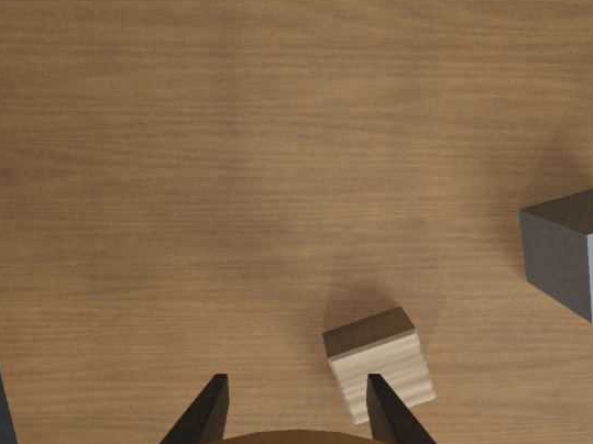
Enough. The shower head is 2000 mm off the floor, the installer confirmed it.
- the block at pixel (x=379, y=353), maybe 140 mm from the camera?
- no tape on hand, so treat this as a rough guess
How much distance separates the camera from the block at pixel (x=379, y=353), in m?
Maybe 0.148 metres.
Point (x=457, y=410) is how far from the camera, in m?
Looks like 0.184 metres.
